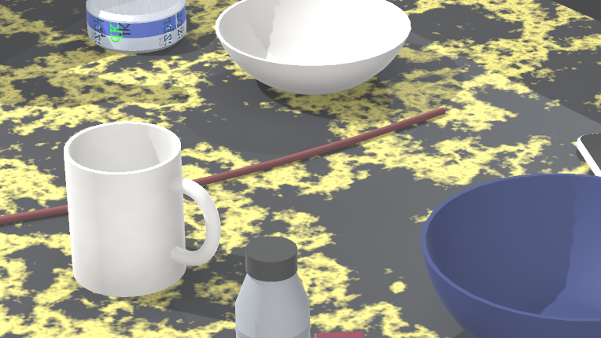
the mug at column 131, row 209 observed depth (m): 1.26
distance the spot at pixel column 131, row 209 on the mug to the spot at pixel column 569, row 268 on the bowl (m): 0.29
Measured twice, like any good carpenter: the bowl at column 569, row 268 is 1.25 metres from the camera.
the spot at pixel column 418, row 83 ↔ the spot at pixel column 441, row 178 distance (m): 0.16
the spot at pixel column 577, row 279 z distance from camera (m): 1.25
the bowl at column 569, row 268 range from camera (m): 1.25
